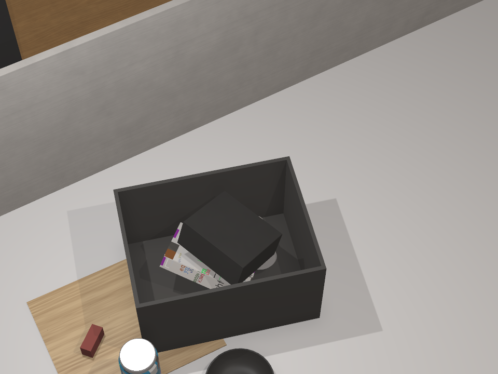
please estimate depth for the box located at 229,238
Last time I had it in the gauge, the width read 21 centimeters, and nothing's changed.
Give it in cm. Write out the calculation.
Real size = 21.0 cm (from the question)
Opposite edges: (196, 212), (262, 264)
Apparent size = sqrt((262 - 196)**2 + (264 - 212)**2) = 84 px
Focal length ~ 940 px
Distance = focal length * real size / apparent size = 940 * 21.0 / 84 = 235.0 cm
